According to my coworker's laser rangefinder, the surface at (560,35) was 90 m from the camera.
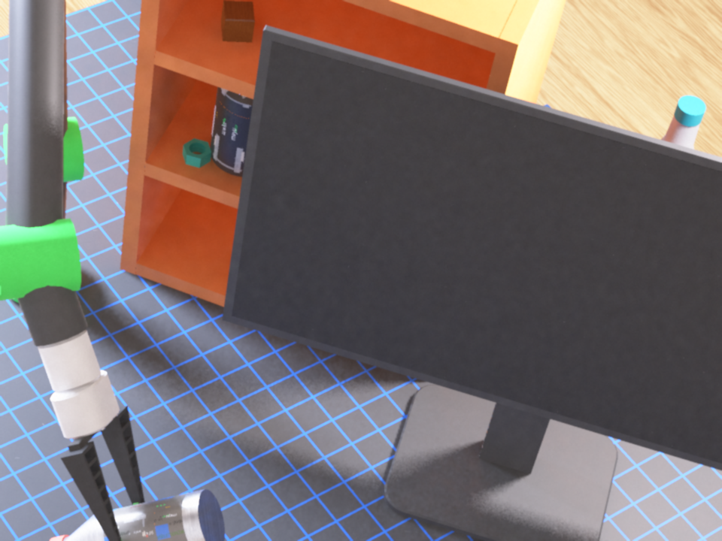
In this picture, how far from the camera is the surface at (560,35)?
Roughly 3.86 m. The 90 m figure must have the wrong number or unit.
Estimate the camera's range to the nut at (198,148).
2.02 m
